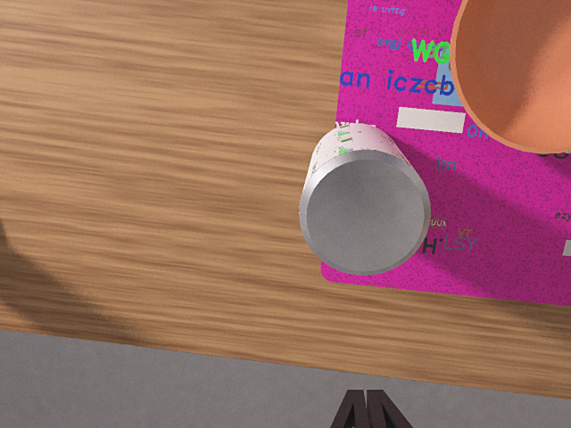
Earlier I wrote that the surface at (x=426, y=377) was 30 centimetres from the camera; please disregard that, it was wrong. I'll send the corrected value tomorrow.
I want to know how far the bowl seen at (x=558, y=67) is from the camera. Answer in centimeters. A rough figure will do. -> I'd estimate 32 centimetres.
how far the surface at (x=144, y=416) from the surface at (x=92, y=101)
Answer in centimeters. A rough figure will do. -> 132 centimetres
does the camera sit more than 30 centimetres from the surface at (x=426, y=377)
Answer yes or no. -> yes
